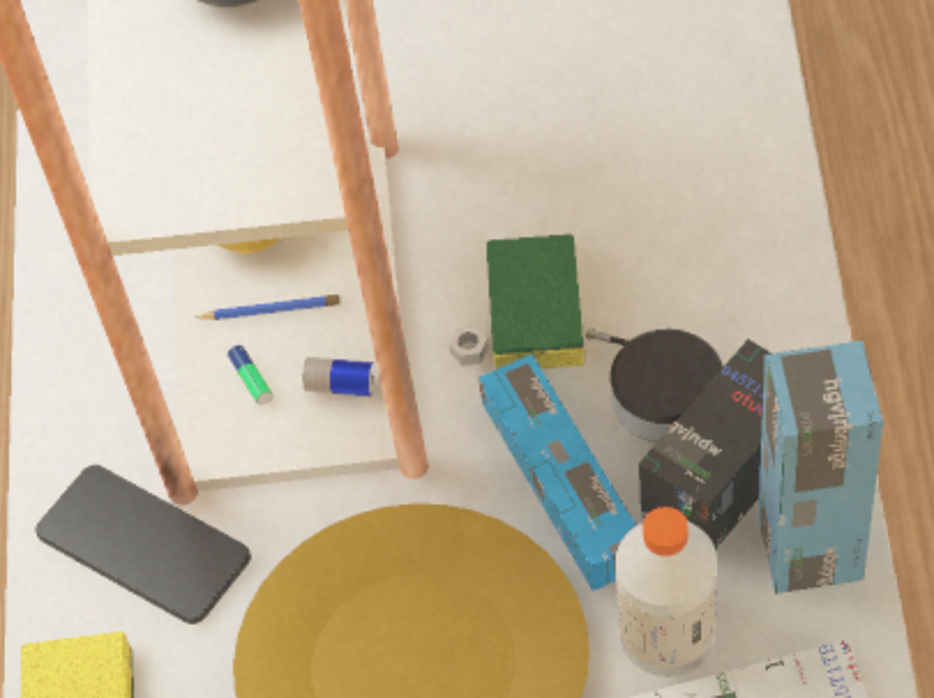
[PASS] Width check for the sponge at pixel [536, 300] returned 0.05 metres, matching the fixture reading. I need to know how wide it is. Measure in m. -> 0.05 metres.
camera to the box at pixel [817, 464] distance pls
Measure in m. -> Approximately 1.19 metres.
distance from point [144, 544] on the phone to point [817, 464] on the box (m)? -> Approximately 0.39 metres.
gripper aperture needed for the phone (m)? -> Approximately 0.05 metres.
